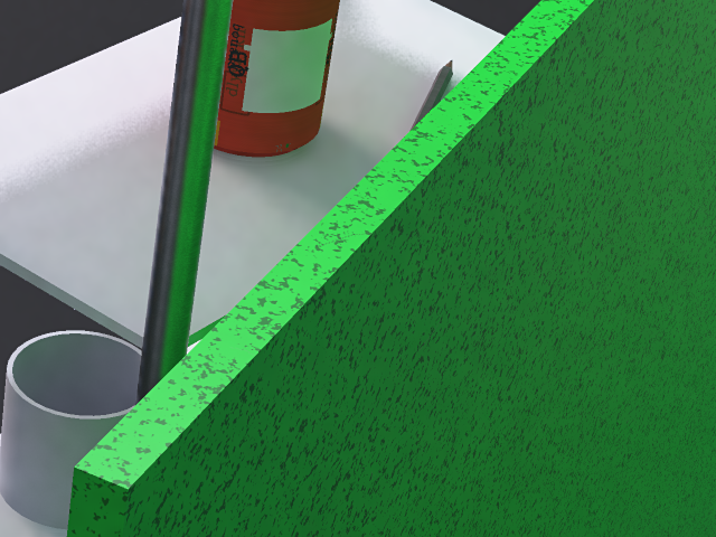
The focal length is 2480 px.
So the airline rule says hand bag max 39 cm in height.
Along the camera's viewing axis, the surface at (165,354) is 114.5 cm out.
